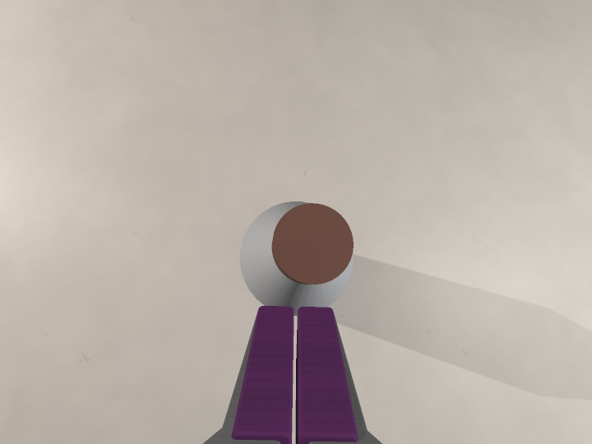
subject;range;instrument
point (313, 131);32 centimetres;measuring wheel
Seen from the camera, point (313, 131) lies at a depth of 32 centimetres.
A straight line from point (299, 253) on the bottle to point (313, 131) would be 23.7 centimetres long.
